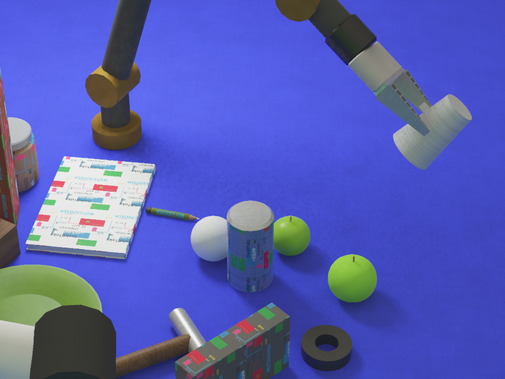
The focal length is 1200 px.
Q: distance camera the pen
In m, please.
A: 1.85
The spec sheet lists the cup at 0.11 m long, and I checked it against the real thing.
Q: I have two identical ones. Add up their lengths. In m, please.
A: 0.22
